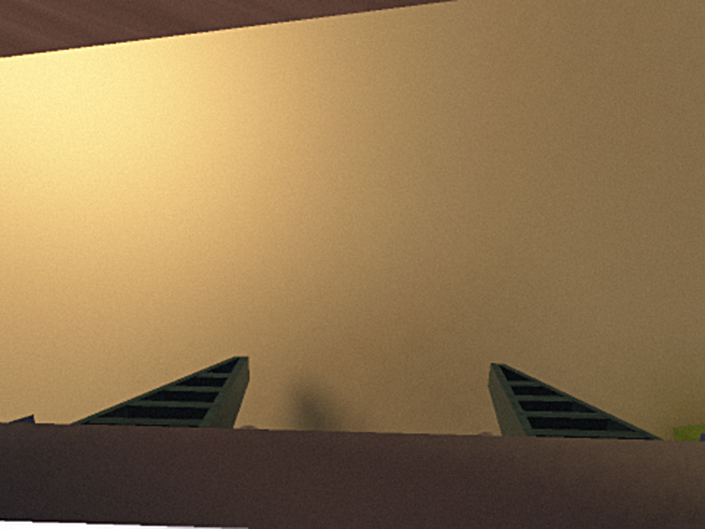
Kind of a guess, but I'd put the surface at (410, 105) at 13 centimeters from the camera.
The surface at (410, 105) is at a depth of 15 centimeters.
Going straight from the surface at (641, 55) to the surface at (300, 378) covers 13 centimeters.
